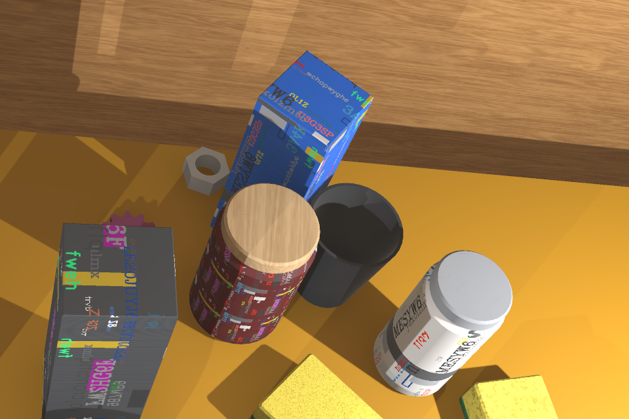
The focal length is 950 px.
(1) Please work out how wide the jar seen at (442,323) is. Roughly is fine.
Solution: 7 cm
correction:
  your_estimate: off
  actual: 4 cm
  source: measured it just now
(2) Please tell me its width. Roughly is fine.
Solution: 4 cm
